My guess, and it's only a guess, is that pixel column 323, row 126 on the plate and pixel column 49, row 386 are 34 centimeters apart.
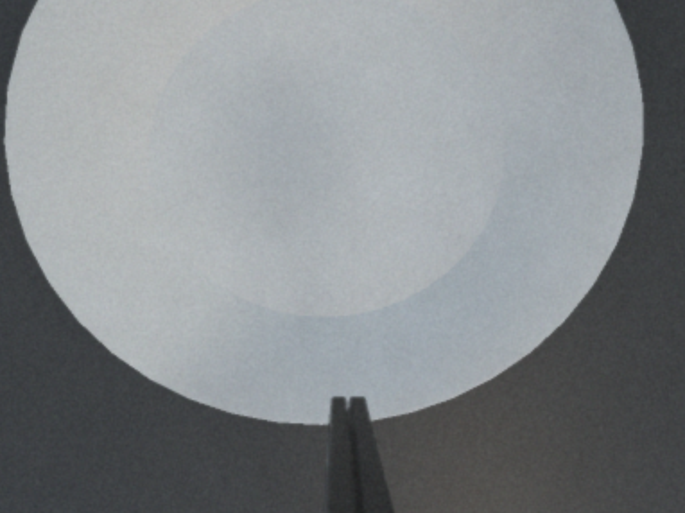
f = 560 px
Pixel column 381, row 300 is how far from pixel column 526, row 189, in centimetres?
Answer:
6.5
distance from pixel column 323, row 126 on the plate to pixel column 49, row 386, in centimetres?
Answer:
17.1
